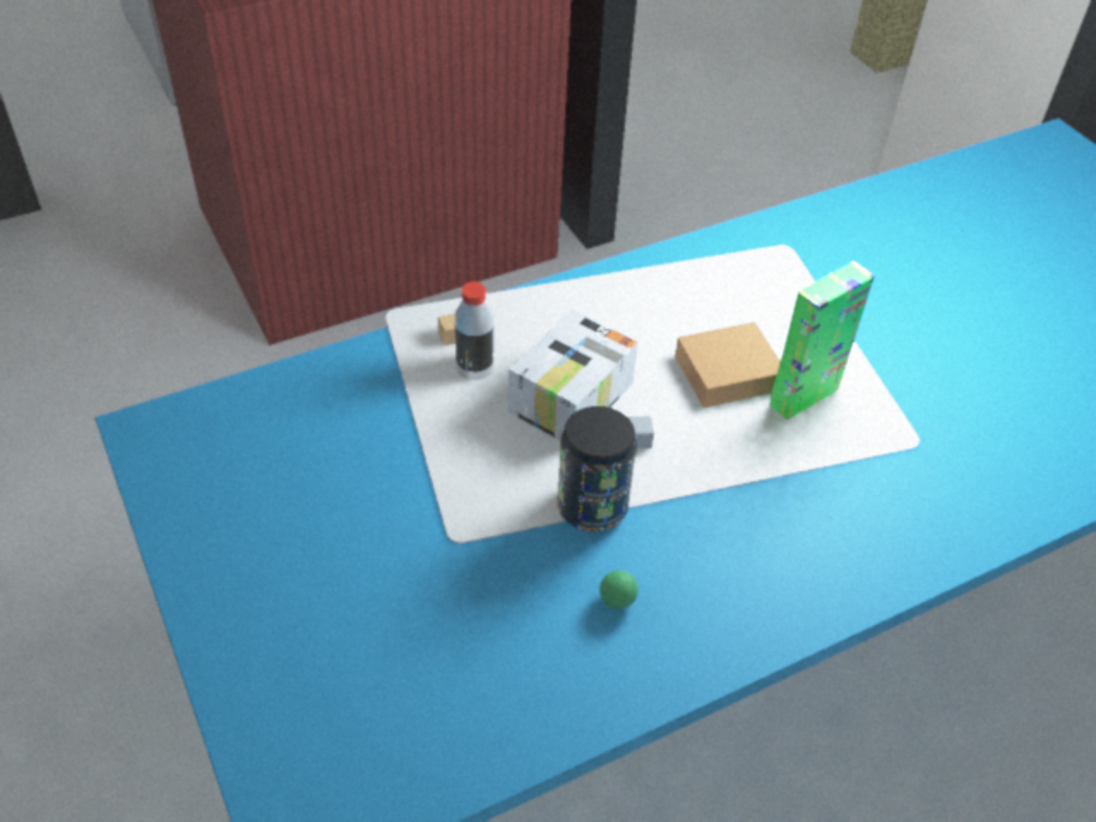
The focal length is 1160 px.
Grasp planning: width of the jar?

0.08 metres

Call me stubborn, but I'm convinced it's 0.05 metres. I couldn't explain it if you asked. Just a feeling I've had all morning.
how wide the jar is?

0.08 metres

